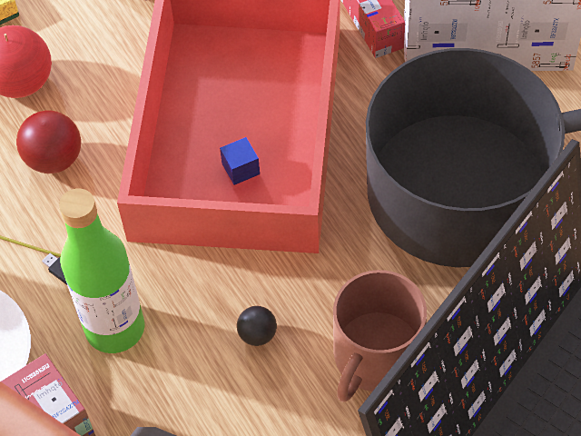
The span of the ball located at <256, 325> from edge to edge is 0.04 meters.
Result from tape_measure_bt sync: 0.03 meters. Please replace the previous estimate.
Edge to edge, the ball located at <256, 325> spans 0.03 meters.
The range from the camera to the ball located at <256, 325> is 1.07 meters.
